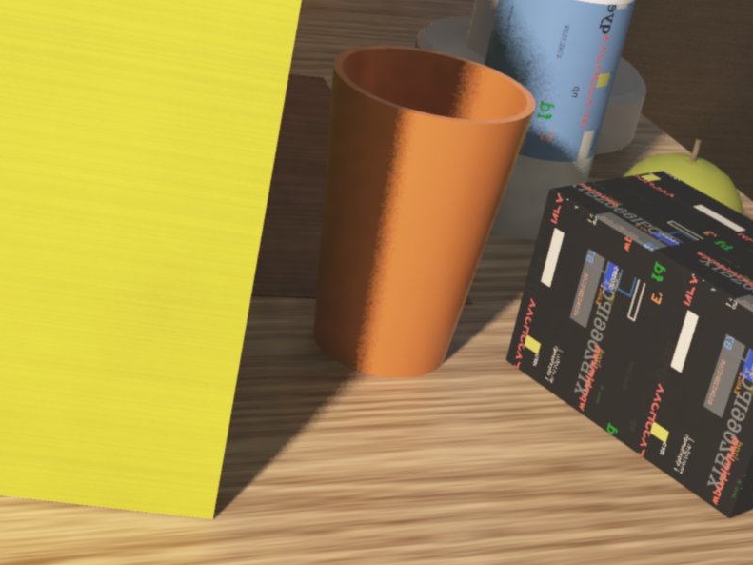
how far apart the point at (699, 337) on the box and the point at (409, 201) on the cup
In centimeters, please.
11.2
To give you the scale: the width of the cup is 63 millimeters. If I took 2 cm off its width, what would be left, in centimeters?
4.3
